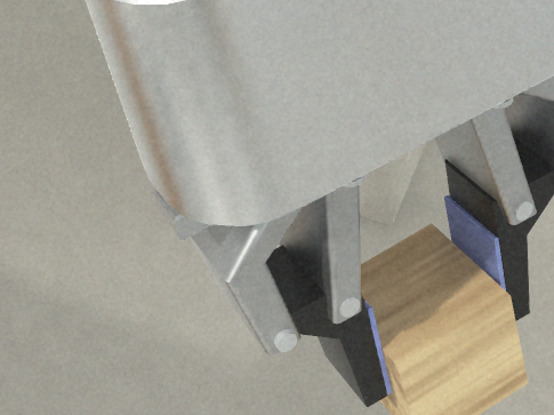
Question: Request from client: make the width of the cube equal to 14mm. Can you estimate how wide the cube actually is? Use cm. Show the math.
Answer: Distance ≈ 25.3 cm
Endpoints: (385, 362), (500, 288)
Span in the image = sqrt((500 - 385)^2 + (362 - 288)^2) = 137 px
Focal length ≈ 1170 px
True span = distance * span in the image / focal length = 25.3 * 137 / 1170 = 3.0 cm
